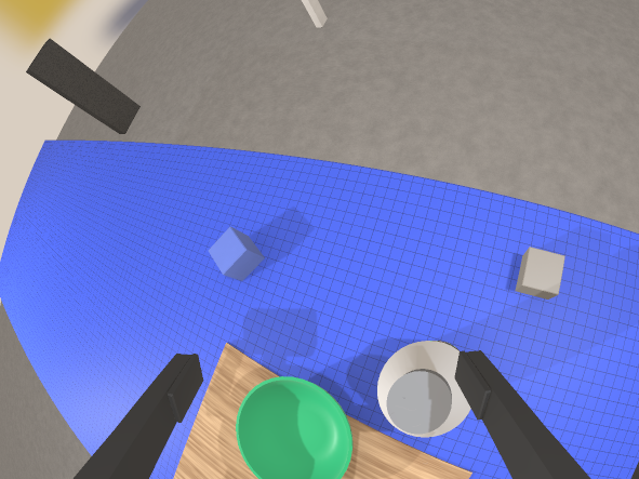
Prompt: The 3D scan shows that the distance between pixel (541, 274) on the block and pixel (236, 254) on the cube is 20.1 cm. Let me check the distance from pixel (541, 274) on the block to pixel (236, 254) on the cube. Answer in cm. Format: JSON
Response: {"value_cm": 20.1}

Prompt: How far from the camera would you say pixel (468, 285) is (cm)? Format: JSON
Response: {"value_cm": 19.6}

